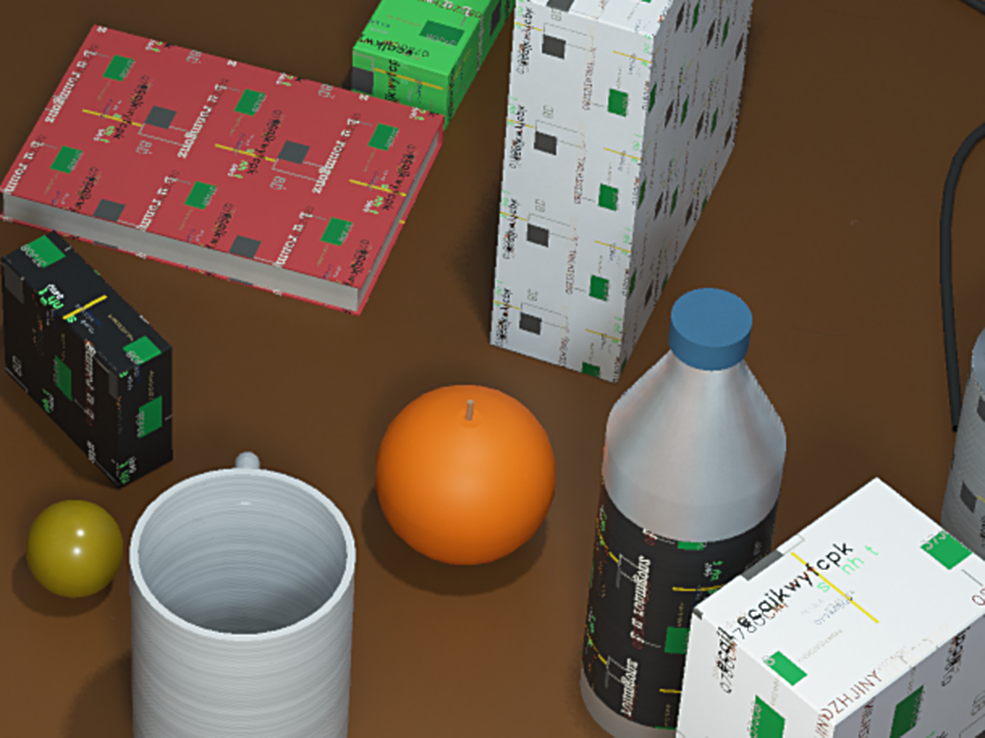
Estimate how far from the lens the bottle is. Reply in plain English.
1.58 m from the camera.

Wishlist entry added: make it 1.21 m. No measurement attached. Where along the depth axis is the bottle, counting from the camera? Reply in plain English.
1.58 m from the camera.

